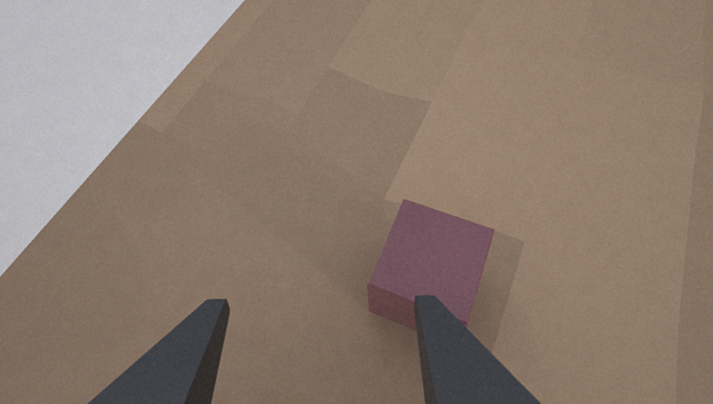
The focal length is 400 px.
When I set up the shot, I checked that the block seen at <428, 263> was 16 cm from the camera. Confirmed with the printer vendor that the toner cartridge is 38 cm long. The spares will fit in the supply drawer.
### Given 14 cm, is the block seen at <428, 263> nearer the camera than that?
no

